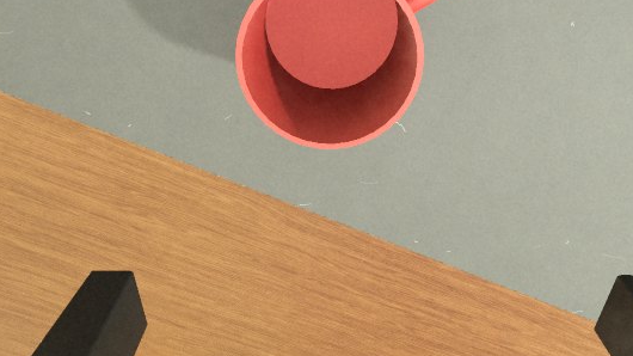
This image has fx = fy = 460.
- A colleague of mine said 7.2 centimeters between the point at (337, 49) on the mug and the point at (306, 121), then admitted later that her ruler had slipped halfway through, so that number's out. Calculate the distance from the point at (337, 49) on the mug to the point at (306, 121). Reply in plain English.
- In the real scene, the point at (337, 49) on the mug and the point at (306, 121) are separated by 6.6 centimeters, point to point.
